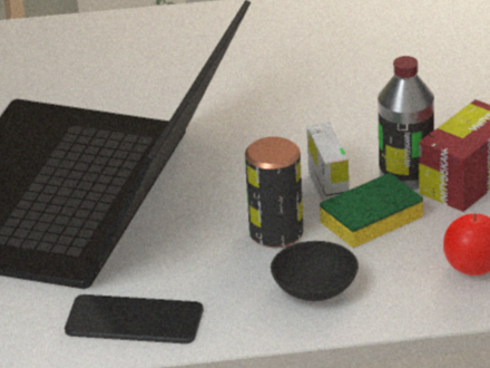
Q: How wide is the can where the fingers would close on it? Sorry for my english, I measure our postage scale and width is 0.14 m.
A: 0.06 m
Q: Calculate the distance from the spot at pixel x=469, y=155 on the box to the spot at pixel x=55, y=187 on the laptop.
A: 0.52 m
